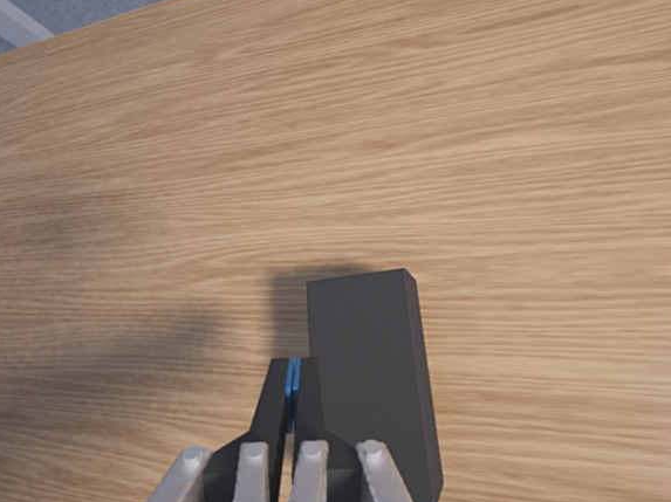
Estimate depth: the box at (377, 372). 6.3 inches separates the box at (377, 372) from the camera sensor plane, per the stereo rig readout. 6.3 inches
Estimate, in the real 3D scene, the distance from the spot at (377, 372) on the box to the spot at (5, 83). 17.8 inches
